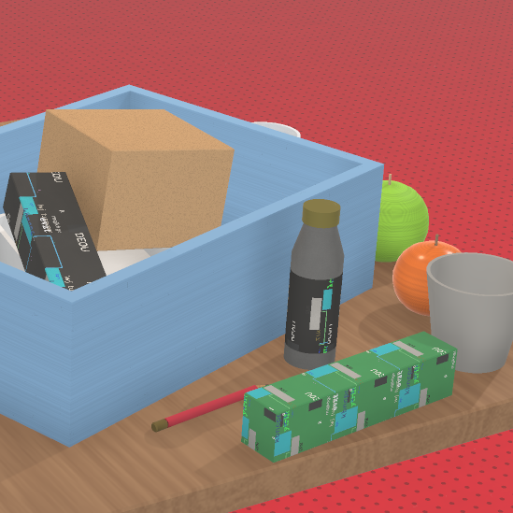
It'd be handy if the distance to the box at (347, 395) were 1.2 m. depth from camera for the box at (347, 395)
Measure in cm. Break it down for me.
Real size ≈ 5.6 cm
Opposite edges: (337, 360), (361, 429)
Size in the image = √((361 - 337)² + (429 - 360)²) = 73 px
Focal length ≈ 1740 px
Distance from the camera = focal length × real size / size in the image = 1740 × 5.6 / 73 = 133.5 cm
